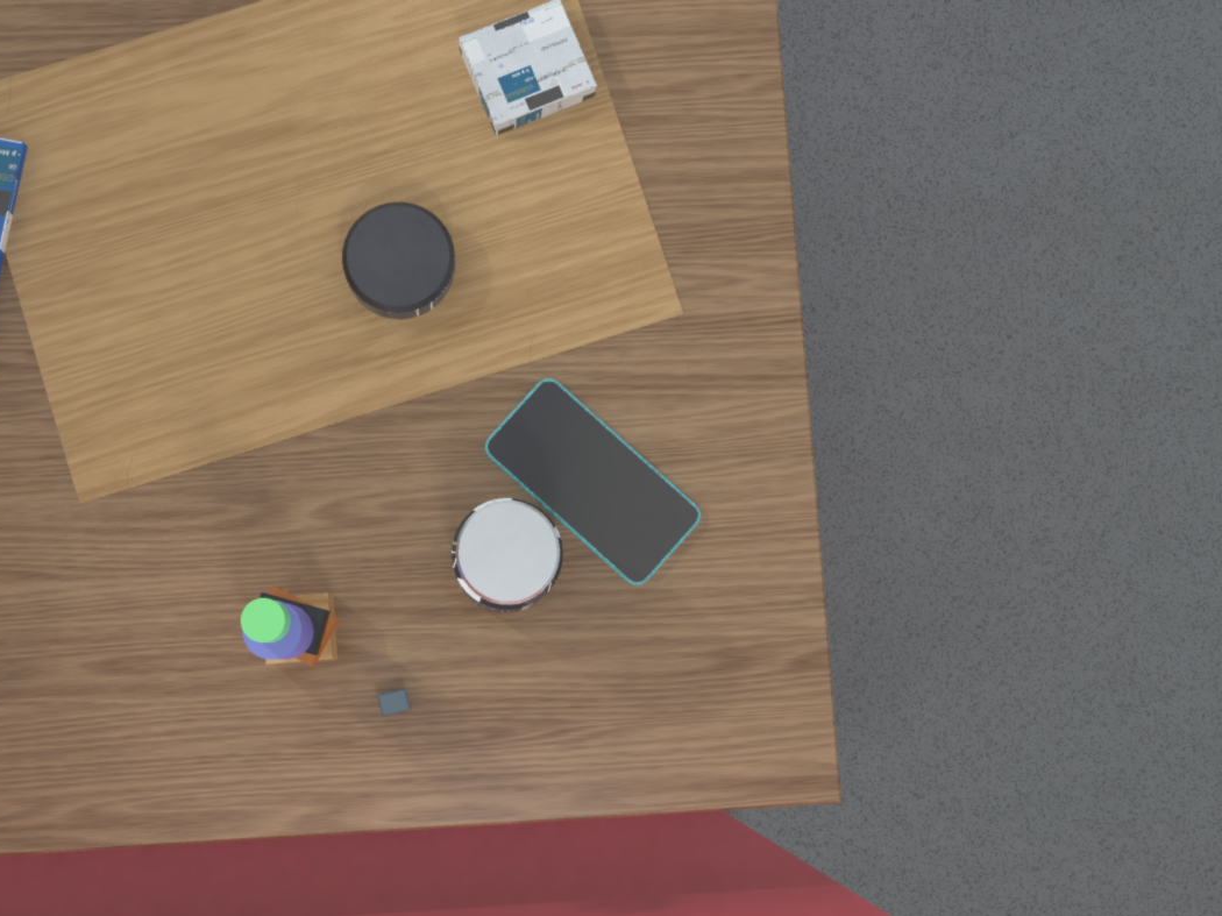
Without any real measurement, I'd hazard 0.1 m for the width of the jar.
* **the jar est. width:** 0.08 m.
